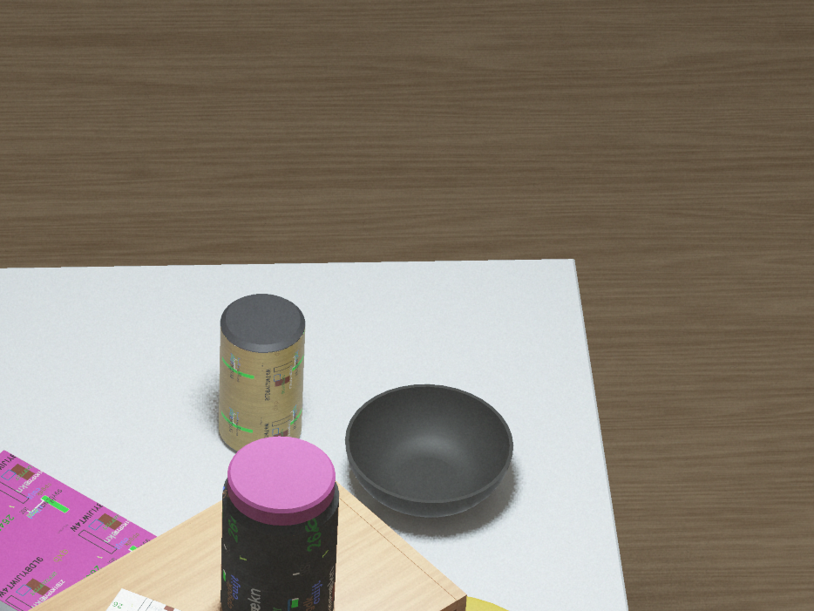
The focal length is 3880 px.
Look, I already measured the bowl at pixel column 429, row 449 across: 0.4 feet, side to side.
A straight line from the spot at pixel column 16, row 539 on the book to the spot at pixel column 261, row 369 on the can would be 0.7 feet long.
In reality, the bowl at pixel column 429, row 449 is 0.4 feet wide.
